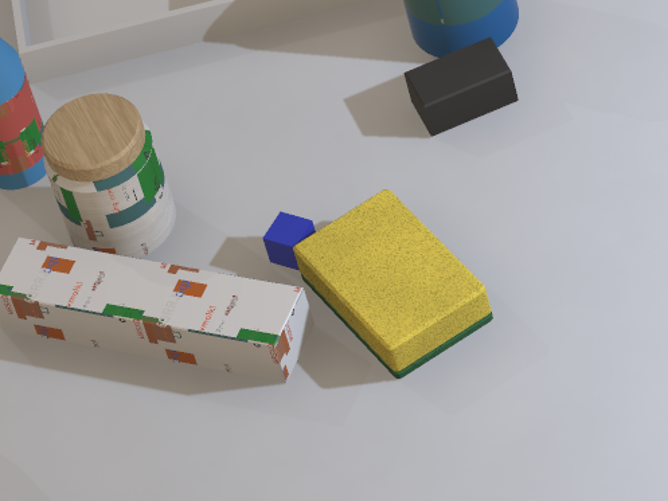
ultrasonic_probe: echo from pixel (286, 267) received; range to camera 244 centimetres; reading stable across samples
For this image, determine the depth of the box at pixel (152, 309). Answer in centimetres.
240 centimetres

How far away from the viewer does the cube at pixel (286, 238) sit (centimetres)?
243 centimetres

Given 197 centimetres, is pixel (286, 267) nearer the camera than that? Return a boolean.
false

